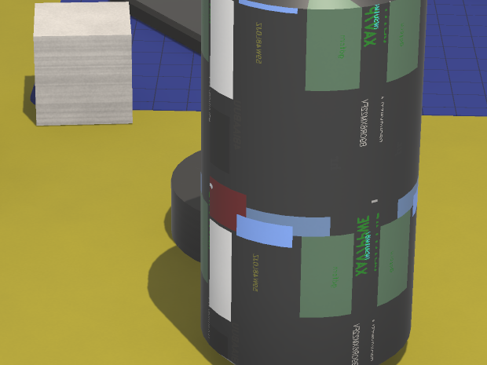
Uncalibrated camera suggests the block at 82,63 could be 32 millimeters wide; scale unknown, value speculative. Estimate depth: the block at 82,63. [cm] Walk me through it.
Real span ≈ 3.6 cm
Endpoints: (35, 64), (131, 62)
Span in pixels = √((131 − 35)² + (64 − 62)²) = 96 px
Focal length ≈ 1950 px
Depth = focal length × real span / span in pixels = 1950 × 3.6 / 96 = 73.1 cm
